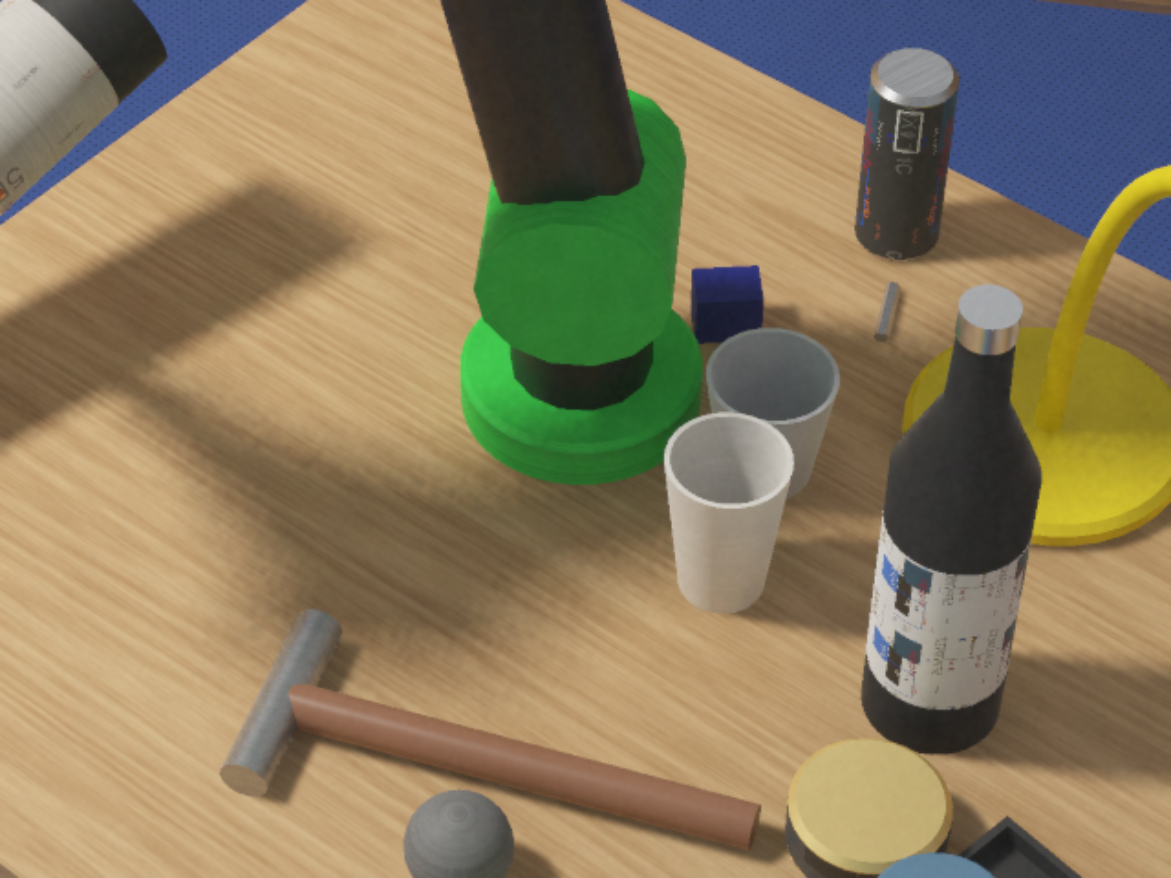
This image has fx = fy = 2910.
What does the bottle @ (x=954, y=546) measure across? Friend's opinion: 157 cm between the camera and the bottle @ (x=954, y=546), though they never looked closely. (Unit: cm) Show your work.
Distance from the camera ≈ 145.0 cm
Opposite edges: (885, 510), (1032, 529)
Size in the image = sqrt((1032 - 885)^2 + (529 - 510)^2) = 148 px
Real size = distance from the camera * size in the image / focal length = 145.0 * 148 / 2910 = 7.4 cm
